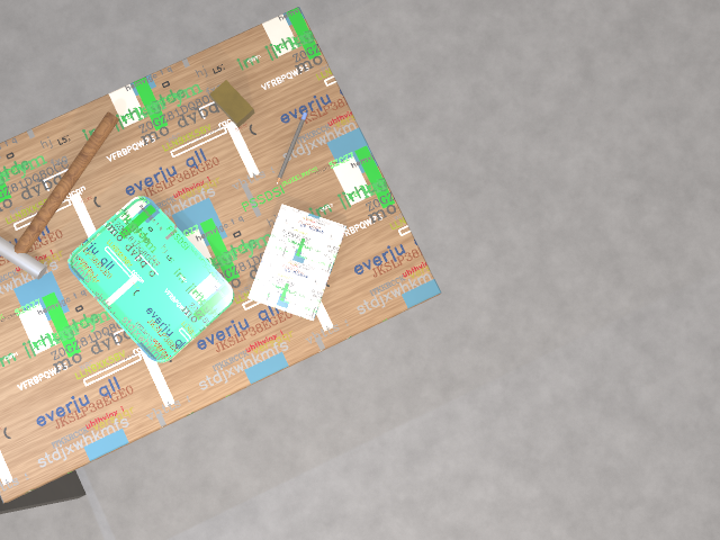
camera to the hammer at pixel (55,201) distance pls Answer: around 2.06 m
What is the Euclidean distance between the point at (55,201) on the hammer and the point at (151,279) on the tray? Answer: around 0.21 m
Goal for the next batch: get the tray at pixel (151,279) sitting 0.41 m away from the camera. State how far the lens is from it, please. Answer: around 2.06 m
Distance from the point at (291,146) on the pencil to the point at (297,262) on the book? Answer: around 0.21 m
